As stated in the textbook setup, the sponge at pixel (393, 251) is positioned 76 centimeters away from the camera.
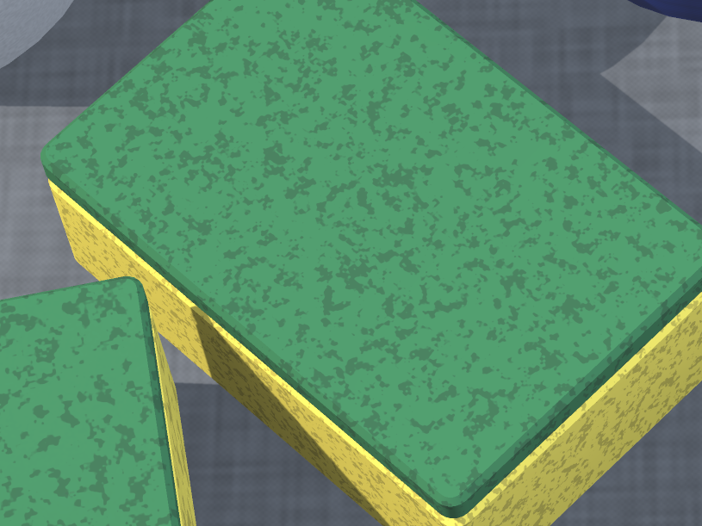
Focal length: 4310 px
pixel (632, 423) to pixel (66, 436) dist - 10 centimeters.
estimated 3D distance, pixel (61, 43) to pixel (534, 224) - 12 centimeters.
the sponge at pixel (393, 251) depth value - 76 centimeters.
